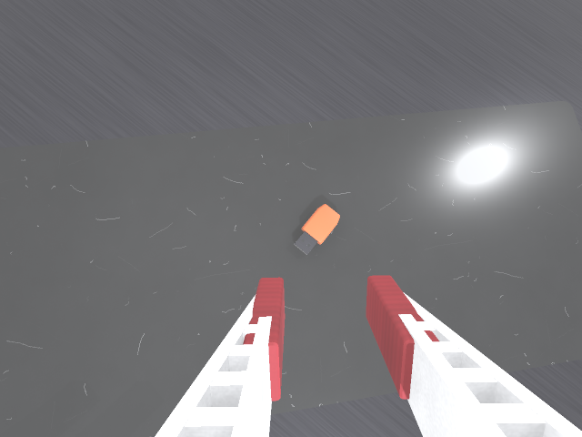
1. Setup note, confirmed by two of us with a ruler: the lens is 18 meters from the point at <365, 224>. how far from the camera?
18 meters can't be right. It looks like about 0.214 meters.
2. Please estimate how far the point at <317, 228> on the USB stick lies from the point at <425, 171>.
0.1 meters
